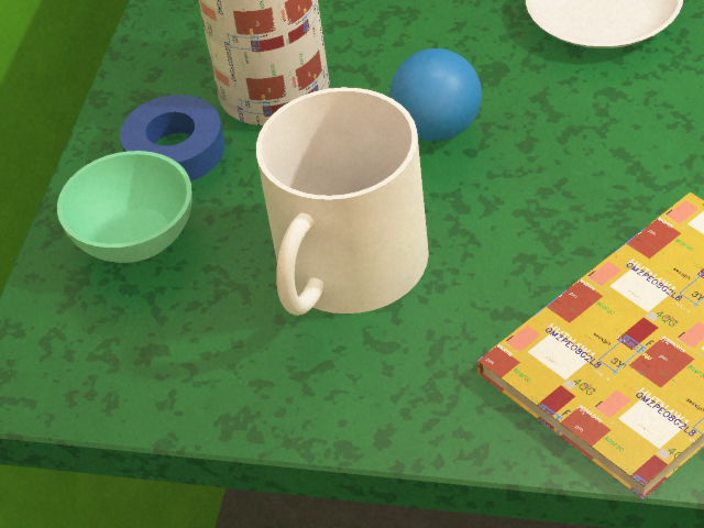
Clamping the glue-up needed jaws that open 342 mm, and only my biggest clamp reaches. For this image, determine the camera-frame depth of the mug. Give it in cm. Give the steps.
Actual size ~ 8.8 cm
Opposite edges: (268, 211), (421, 189)
Size in the image = sqrt((421 - 268)**2 + (211 - 189)**2) = 155 px
Focal length ~ 1710 px
Depth = focal length * actual size / size in the image = 1710 * 8.8 / 155 = 97.1 cm
